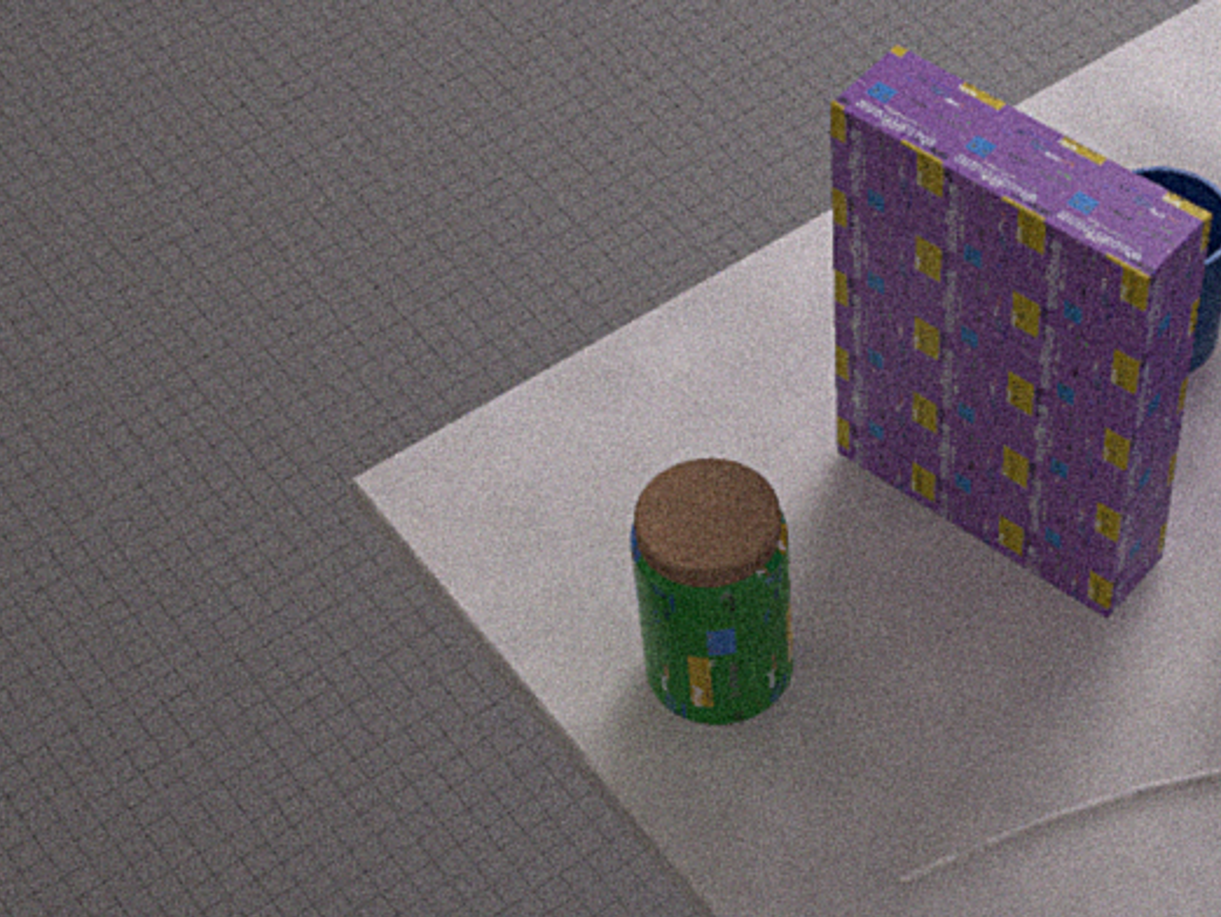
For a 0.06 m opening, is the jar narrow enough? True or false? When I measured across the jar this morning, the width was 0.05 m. true
